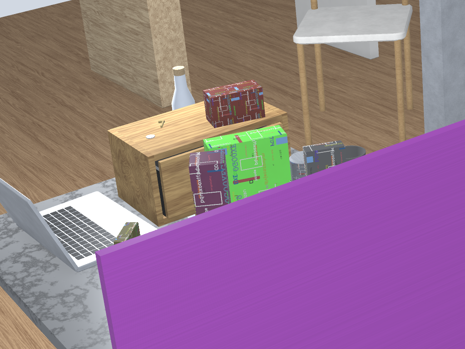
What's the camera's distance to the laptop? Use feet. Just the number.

8.2

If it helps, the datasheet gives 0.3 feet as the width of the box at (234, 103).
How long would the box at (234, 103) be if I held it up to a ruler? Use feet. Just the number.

0.4

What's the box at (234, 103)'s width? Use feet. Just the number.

0.3

